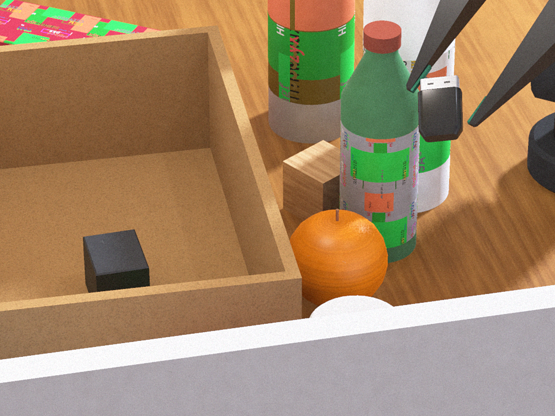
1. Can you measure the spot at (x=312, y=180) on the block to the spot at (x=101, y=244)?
0.2 m
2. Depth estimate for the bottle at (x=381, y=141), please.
1.94 m
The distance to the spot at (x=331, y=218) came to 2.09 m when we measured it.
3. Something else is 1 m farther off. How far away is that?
3.09 m
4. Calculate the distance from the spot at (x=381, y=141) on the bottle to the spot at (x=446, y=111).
0.23 m
